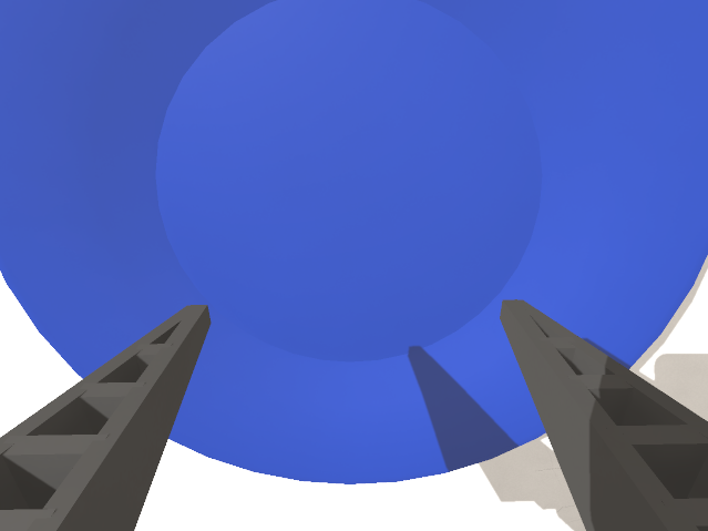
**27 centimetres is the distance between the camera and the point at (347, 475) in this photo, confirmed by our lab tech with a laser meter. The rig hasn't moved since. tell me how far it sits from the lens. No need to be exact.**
27 centimetres

